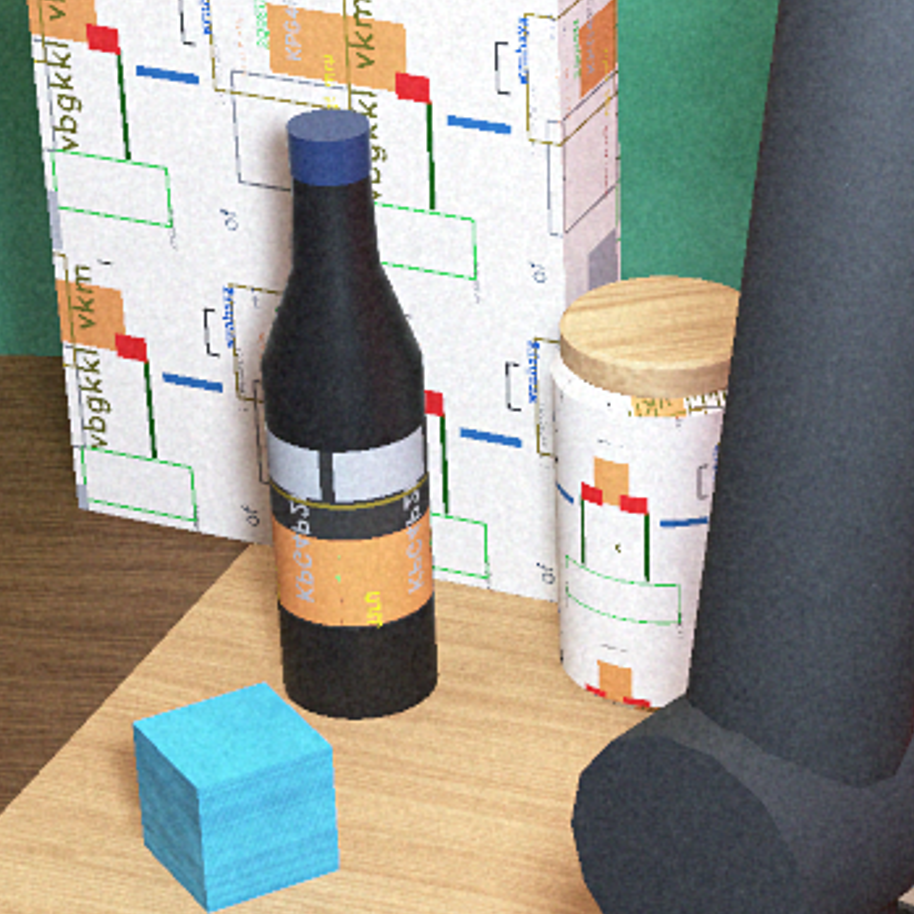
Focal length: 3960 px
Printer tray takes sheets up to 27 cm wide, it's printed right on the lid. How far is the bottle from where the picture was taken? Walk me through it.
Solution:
Real span ≈ 23.6 cm
Edges: (328, 108), (361, 718)
Apparent span = √((361 − 328)² + (718 − 108)²) = 611 px
Distance from the camera = focal length × real span / apparent span = 3960 × 23.6 / 611 = 153.0 cm
